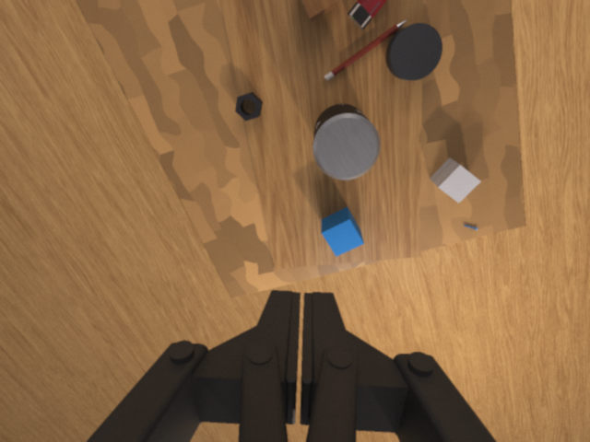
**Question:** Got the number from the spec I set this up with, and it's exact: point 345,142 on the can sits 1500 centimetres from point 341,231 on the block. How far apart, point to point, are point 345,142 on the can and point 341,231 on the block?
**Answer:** 1500 centimetres can't be right. It looks like about 15.5 centimetres.

